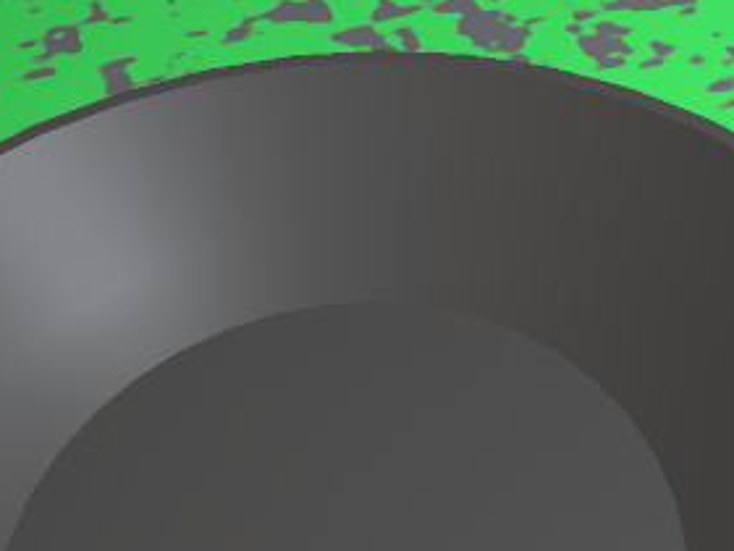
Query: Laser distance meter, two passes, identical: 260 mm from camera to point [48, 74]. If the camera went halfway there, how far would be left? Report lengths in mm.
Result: 130 mm.
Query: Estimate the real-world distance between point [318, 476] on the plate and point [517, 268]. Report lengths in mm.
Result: 52 mm.
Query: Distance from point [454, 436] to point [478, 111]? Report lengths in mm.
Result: 62 mm.
